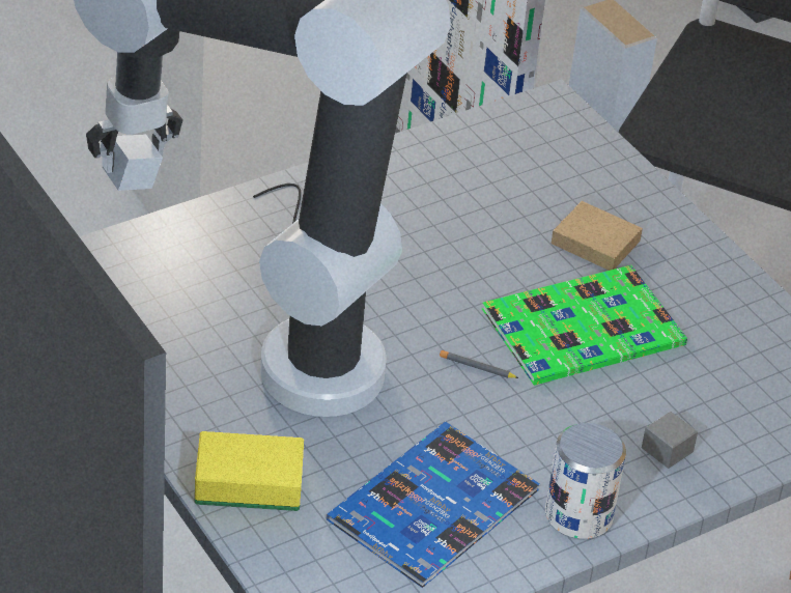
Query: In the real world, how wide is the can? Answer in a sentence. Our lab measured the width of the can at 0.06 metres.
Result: It's 0.06 metres, as stated.
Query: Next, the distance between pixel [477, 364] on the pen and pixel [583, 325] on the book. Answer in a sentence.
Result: I get 0.12 metres.
